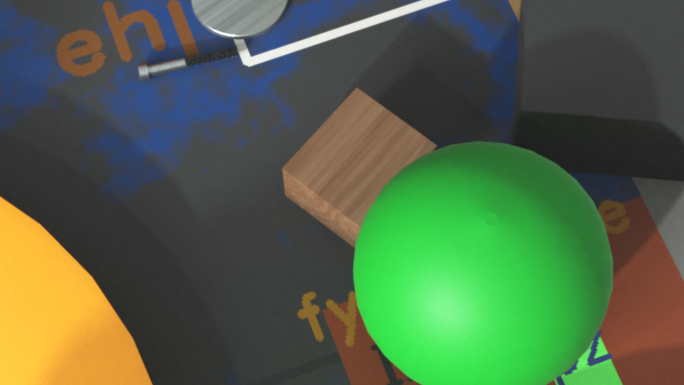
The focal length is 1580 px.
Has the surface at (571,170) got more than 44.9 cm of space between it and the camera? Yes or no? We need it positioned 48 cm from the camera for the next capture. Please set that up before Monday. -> no
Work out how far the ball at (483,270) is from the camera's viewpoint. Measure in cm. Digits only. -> 31.9
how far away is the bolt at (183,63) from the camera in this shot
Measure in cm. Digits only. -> 39.8
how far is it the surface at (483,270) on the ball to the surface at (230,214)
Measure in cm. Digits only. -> 8.7
